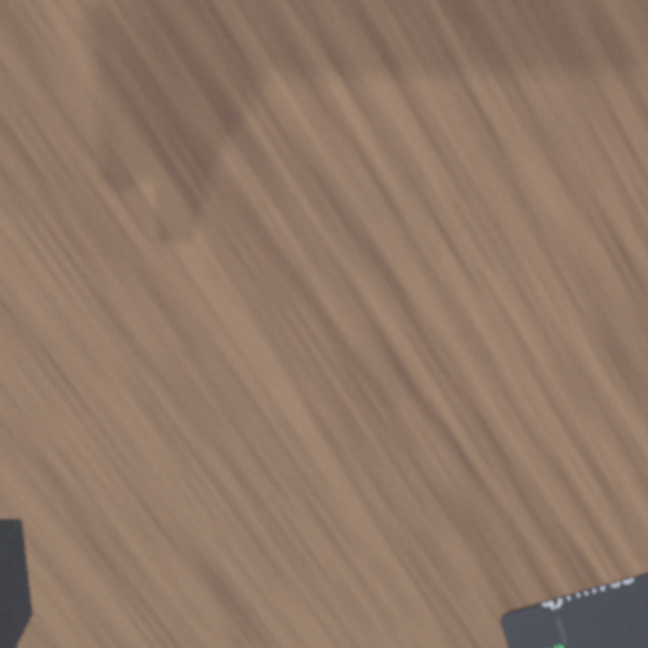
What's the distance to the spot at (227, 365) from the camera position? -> 22.9 centimetres
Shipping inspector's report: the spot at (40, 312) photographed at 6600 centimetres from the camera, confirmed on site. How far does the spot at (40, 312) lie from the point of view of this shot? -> 6600 centimetres can't be right. It looks like about 22.4 centimetres.
